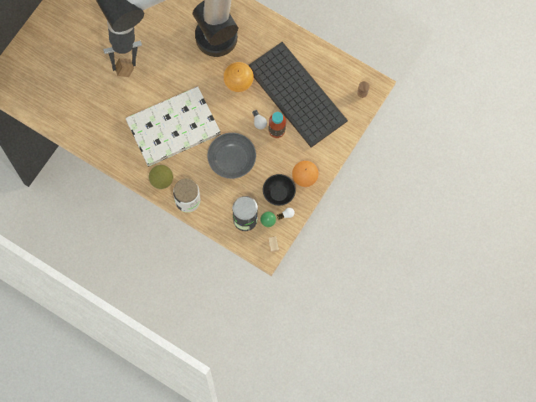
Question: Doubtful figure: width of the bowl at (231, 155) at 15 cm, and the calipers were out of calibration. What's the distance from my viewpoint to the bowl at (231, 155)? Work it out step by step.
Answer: Actual size ≈ 13.2 cm
Edge pixels: (208, 155), (255, 155)
Size in pixels = 255 − 208 = 47 px
Focal length ≈ 1160 px
Distance = focal length × actual size ÷ size in pixels = 1160 × 13.2 ÷ 47 = 325.8 cm
